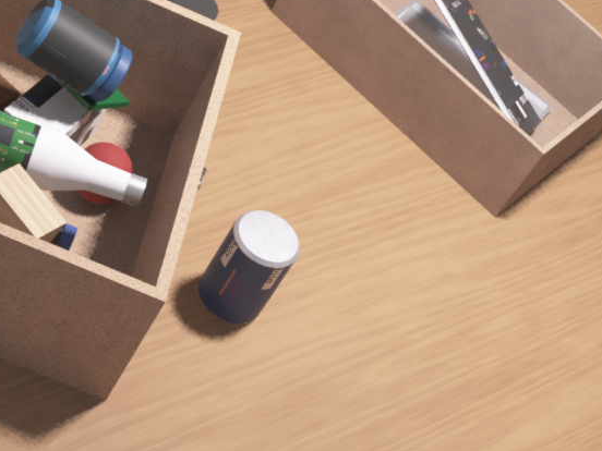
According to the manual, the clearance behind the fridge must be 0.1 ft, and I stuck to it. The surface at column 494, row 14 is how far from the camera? That's 7.8 ft.
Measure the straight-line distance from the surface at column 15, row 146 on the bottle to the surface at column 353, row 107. About 1.9 ft.
